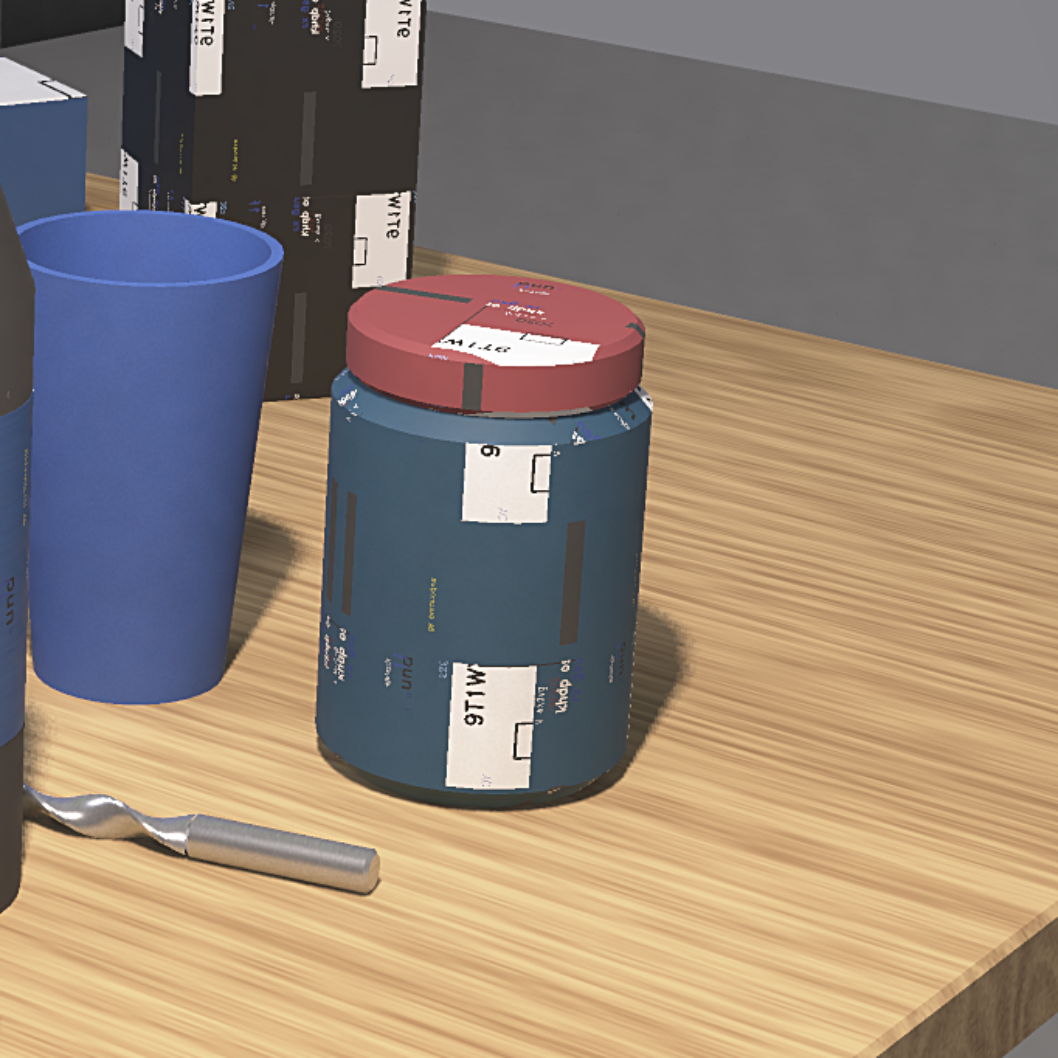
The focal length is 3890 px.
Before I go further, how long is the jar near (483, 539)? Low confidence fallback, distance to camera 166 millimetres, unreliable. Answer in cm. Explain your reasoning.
Depth ≈ 91.5 cm
Edges: (471, 806), (498, 274)
Size in pixels = √((498 − 471)² + (806 − 274)²) = 533 px
Physical size = depth × size in pixels / focal length = 91.5 × 533 / 3890 = 12.5 cm
